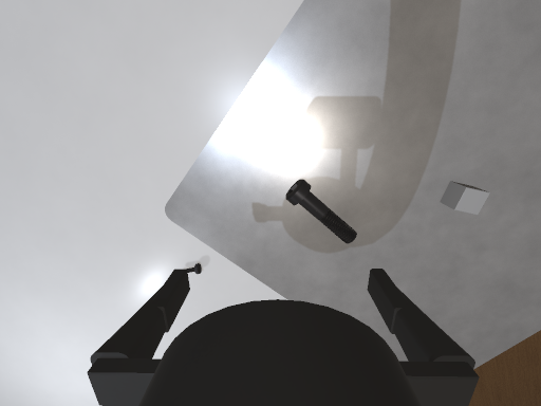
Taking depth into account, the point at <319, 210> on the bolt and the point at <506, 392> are 204.5 centimeters apart.
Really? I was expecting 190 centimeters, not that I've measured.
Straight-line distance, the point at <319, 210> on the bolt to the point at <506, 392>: 204.5 centimeters.
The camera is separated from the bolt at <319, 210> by 27.3 centimeters.
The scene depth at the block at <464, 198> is 25.8 centimeters.
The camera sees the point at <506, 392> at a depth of 137.7 centimeters.
